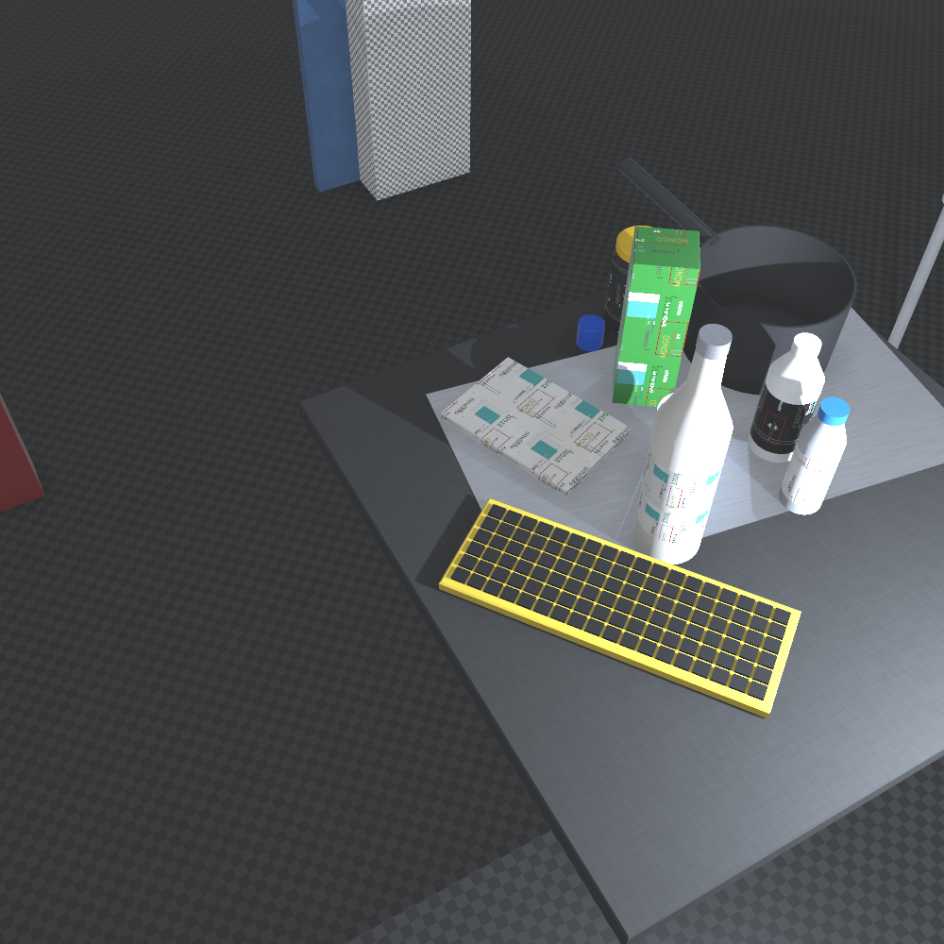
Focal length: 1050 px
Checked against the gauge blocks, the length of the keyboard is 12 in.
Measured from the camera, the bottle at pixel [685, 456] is 34 in away.
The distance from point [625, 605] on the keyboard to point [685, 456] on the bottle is 6 in.
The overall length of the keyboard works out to 12 in.
